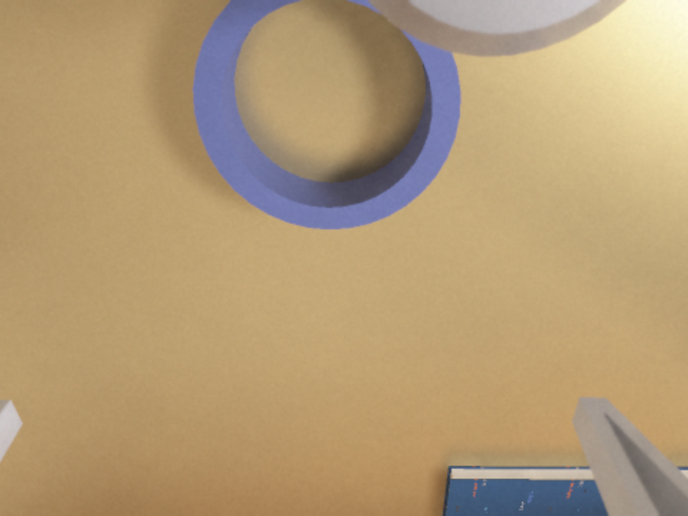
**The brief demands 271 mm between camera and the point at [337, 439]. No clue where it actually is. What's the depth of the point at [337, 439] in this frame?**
Approx. 327 mm.

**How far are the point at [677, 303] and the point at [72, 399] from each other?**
Approx. 330 mm.

